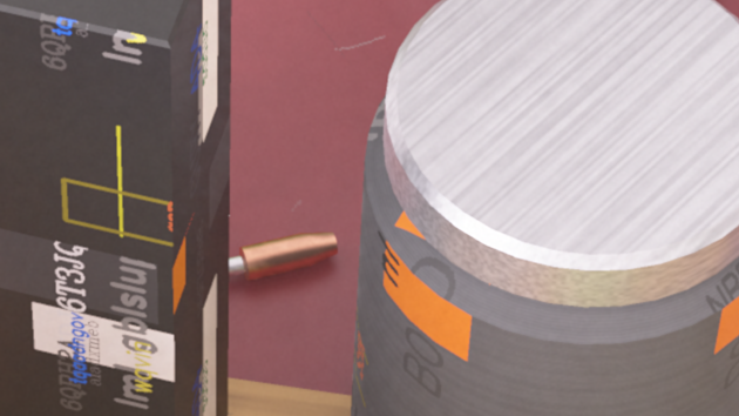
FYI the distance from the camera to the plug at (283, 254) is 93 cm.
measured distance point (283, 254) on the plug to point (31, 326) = 15 cm
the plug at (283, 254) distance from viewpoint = 93 cm
